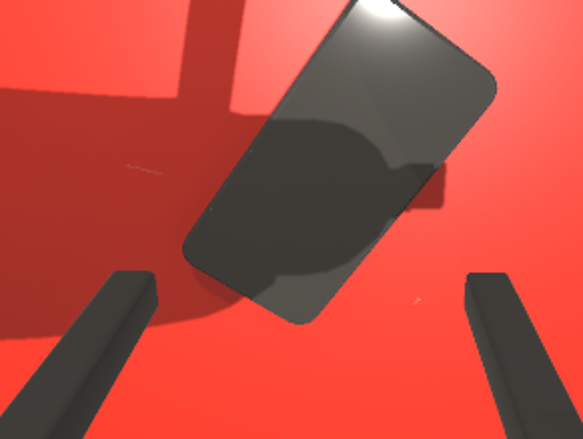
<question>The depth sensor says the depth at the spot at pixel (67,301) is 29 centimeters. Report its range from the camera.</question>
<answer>29 centimeters</answer>
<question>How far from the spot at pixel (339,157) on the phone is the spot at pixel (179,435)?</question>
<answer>approximately 17.8 centimeters</answer>
